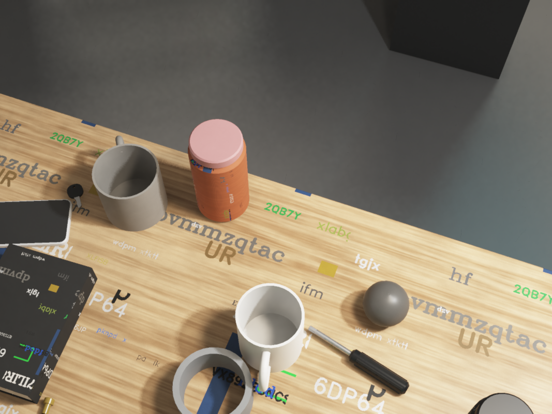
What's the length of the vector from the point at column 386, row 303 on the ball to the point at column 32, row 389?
42.9 cm.

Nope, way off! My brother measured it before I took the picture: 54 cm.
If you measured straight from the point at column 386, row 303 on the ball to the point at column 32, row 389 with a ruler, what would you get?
54 cm.

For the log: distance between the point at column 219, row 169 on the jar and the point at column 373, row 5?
204.3 cm.

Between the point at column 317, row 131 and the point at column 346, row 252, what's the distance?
144 cm.

